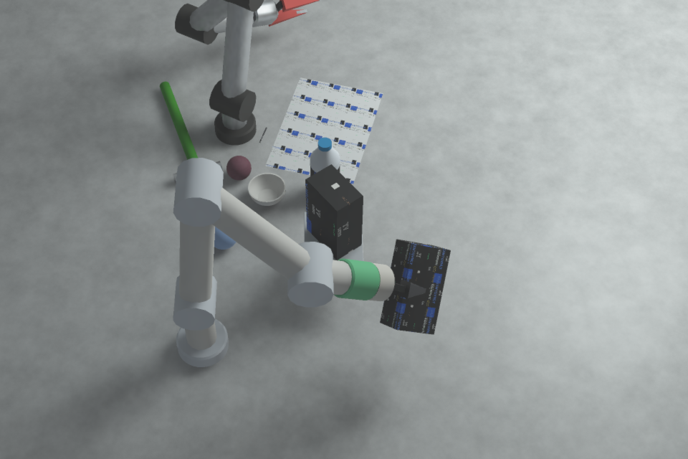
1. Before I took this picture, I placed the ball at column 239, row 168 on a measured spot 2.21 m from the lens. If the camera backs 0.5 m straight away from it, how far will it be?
2.71 m
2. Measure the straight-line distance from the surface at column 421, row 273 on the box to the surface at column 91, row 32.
around 1.1 m
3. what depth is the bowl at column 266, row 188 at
around 2.23 m
